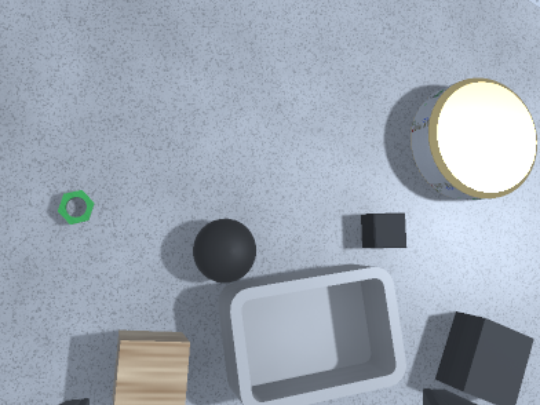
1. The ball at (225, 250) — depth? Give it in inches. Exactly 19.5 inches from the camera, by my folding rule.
19.5 inches
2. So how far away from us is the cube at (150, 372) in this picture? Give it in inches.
18.8 inches
